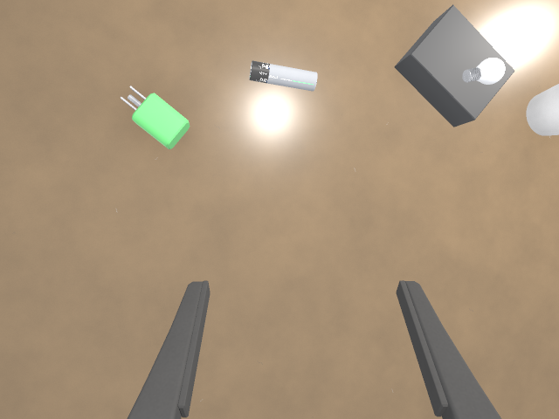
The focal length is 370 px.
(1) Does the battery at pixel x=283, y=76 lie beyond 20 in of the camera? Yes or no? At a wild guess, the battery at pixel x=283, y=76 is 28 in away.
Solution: No.
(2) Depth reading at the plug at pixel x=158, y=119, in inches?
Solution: 13
